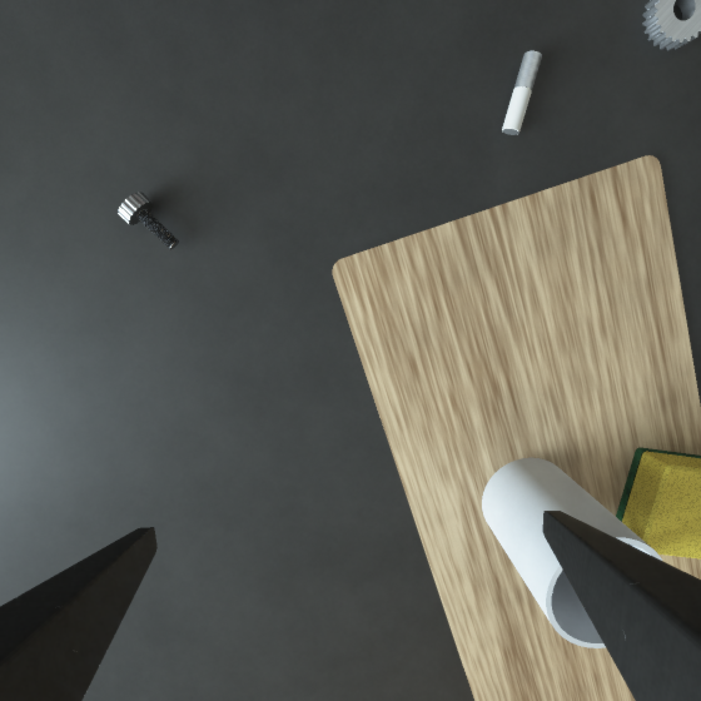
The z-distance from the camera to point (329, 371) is 29cm.
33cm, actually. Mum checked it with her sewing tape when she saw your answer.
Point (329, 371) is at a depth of 33cm.
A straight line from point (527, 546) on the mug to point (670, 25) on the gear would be 36cm long.
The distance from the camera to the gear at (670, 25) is 29cm.
